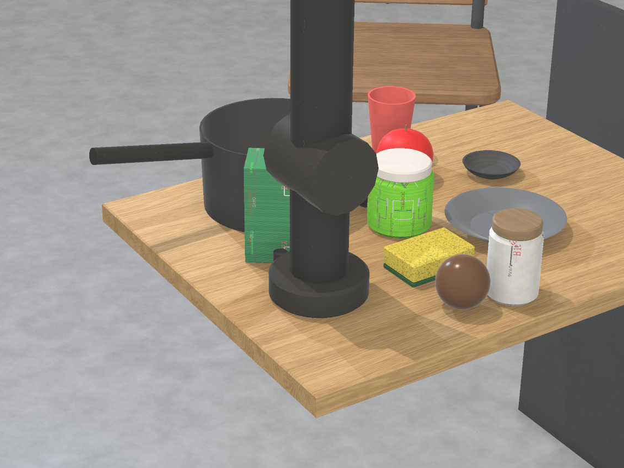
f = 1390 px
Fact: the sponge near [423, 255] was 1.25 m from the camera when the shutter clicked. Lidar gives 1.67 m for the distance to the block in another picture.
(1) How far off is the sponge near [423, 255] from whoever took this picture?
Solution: 1.25 m
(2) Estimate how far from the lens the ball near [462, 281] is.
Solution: 1.18 m
